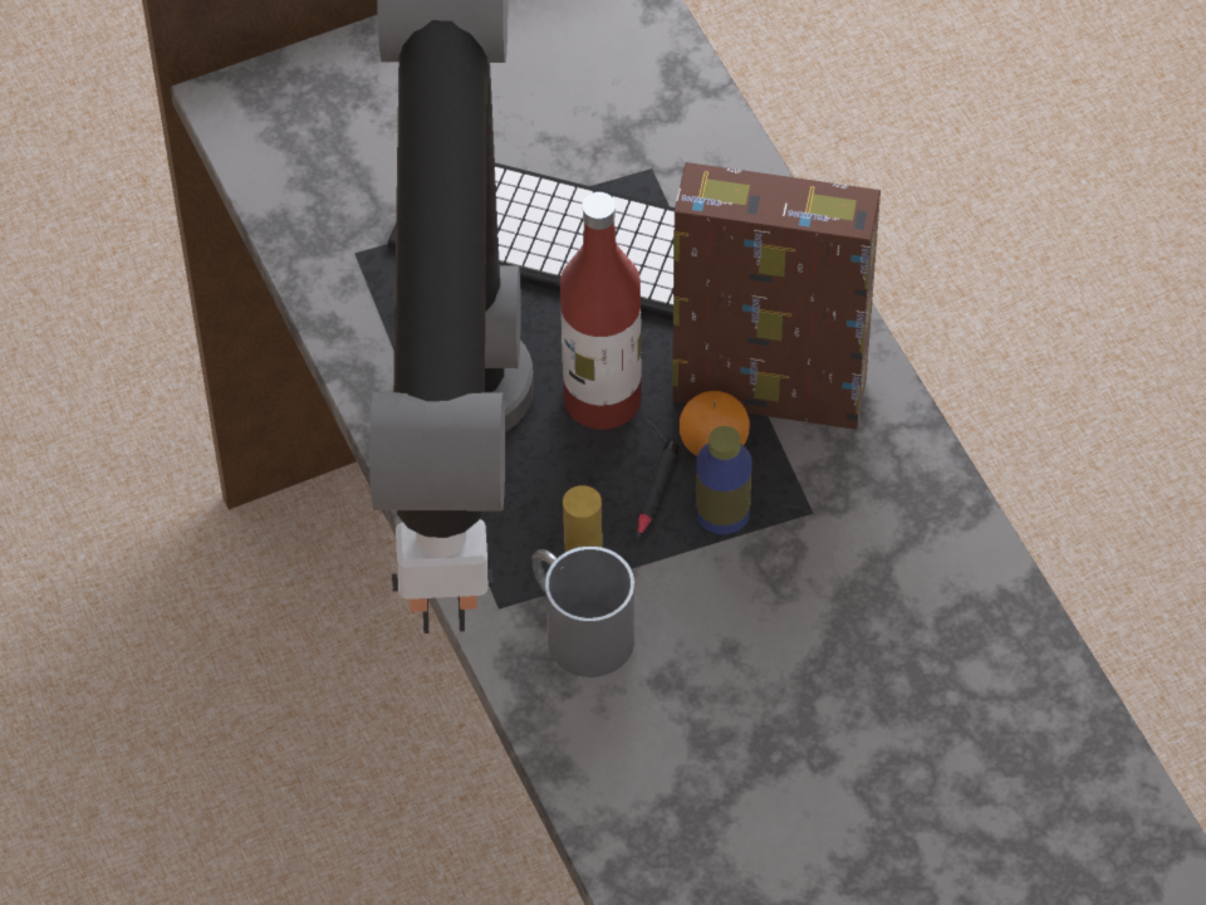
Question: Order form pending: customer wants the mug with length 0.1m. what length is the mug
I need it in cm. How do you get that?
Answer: Depth ≈ 360.1 cm
Opposite edges: (581, 547), (589, 676)
Apparent span = √((589 − 581)² + (676 − 547)²) = 129 px
Focal length ≈ 3880 px
Real span = depth × apparent span ÷ focal length = 360.1 × 129 ÷ 3880 = 12.0 cm
